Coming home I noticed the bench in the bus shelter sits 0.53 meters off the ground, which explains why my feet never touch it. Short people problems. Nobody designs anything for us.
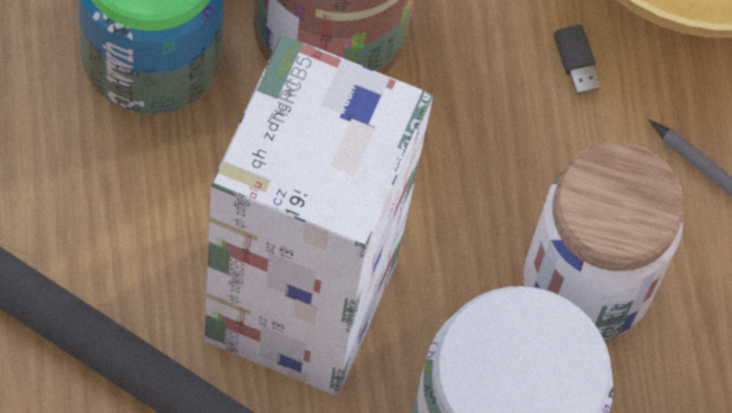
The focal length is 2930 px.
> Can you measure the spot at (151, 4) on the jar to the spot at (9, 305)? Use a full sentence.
The vector from the spot at (151, 4) on the jar to the spot at (9, 305) has a length of 0.16 meters.
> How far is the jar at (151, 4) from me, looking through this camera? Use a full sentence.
The camera depth at the jar at (151, 4) is 1.32 meters.
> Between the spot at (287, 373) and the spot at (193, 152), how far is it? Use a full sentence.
Taking depth into account, the spot at (193, 152) and the spot at (287, 373) are 0.12 meters apart.
